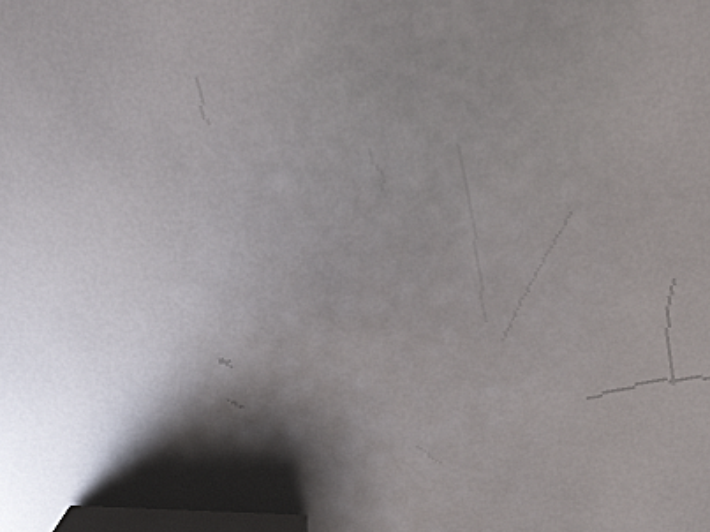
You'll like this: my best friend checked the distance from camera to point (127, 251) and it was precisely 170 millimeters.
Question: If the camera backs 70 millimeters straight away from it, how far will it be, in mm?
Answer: 240 millimeters.

